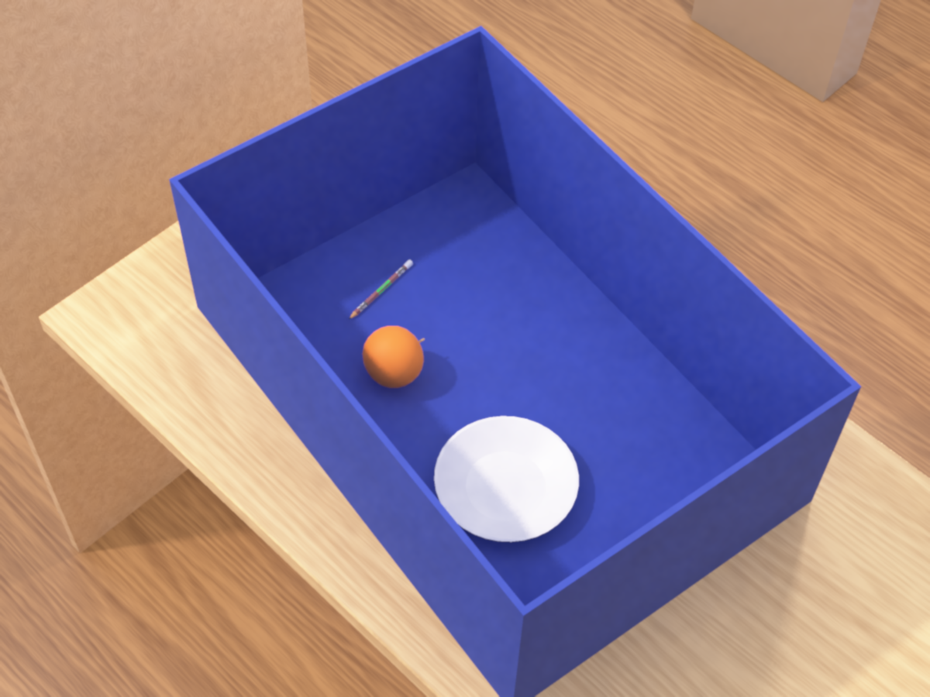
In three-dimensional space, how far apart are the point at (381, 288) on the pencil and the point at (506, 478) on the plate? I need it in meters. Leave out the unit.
0.29

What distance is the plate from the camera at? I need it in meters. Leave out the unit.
1.55

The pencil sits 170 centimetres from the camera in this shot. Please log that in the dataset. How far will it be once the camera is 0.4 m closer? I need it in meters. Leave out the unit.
1.3

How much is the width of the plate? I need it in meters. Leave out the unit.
0.15

